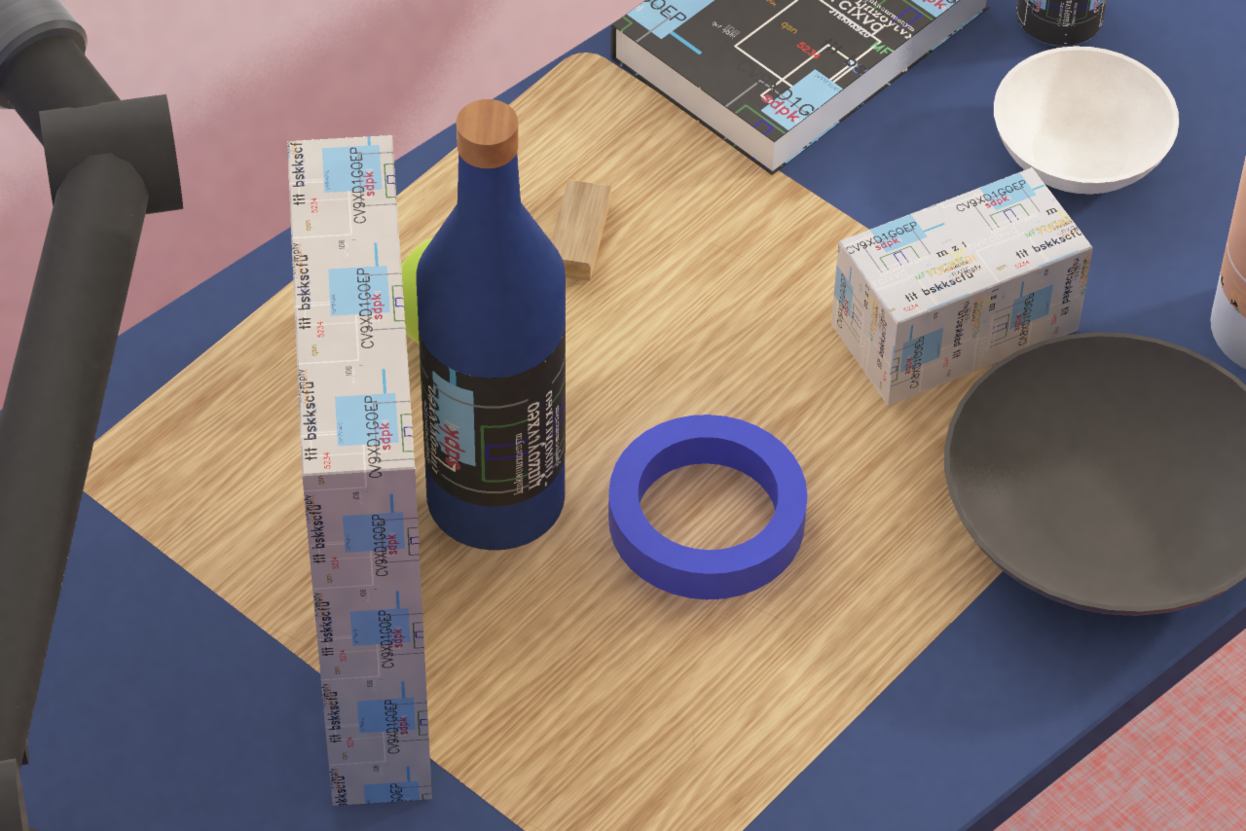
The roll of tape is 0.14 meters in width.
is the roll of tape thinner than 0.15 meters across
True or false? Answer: true
